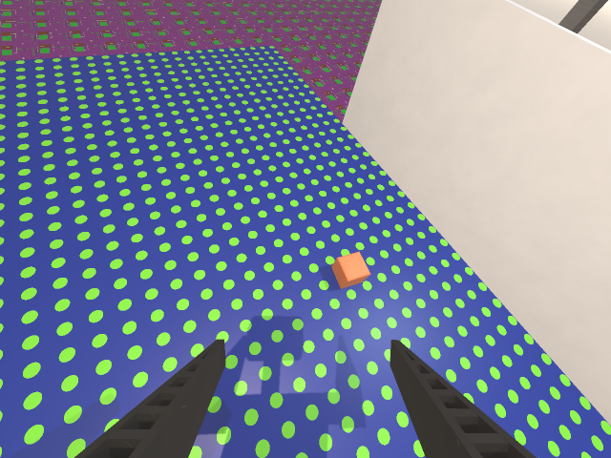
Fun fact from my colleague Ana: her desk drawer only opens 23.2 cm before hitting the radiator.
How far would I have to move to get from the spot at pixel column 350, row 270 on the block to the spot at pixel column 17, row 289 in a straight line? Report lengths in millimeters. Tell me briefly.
approx 347 millimetres
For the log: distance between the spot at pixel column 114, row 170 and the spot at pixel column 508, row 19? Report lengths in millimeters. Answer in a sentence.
That's roughly 748 millimetres.
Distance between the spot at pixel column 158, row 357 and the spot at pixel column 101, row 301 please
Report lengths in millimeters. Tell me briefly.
About 87 millimetres, straight-line.
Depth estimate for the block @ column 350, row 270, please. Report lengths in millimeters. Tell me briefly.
283 millimetres from the camera.
